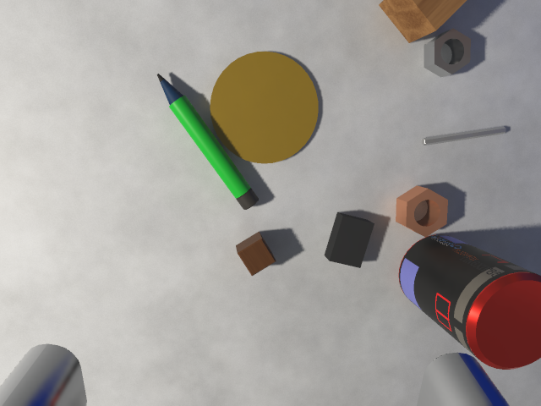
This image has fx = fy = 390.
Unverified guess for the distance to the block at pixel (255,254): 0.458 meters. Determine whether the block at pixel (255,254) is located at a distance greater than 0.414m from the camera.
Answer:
No.
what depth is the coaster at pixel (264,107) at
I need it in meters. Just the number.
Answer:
0.327
